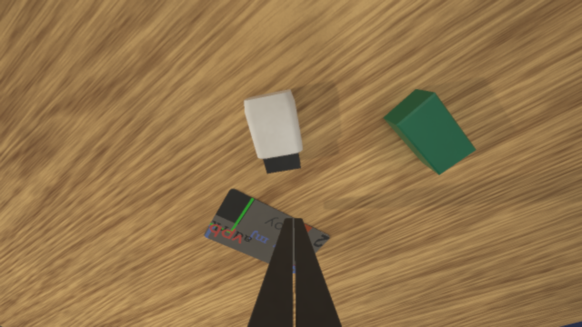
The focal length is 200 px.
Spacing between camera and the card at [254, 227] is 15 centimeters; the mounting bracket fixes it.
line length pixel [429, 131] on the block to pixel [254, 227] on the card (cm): 13
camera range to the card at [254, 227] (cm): 15
